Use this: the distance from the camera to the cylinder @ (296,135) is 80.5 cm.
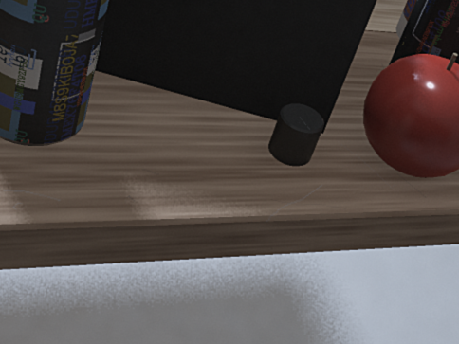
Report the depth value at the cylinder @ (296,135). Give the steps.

Depth ≈ 80.5 cm (from the question)
There's nothing to calculate: the depth is 80.5 cm.
